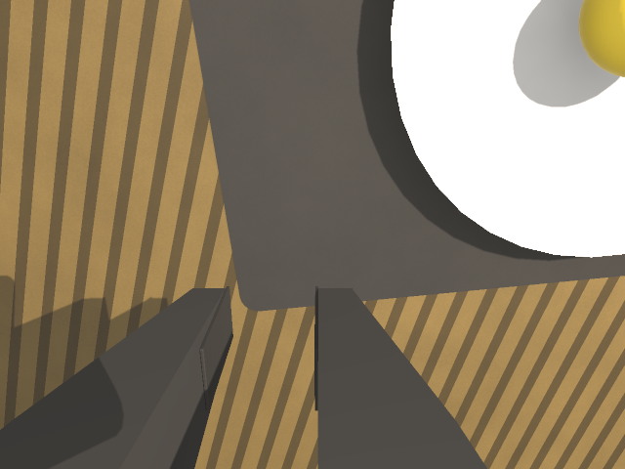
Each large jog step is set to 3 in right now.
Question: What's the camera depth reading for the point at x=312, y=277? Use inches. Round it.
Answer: 8 in

